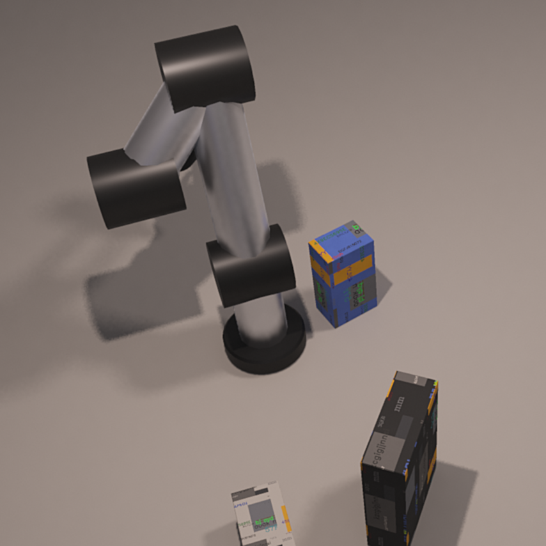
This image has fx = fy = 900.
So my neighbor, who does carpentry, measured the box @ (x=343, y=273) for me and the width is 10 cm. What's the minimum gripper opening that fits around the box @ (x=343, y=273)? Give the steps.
Physical span = 10.0 cm (from the question)
There's nothing to calculate: the width is 10.0 cm.
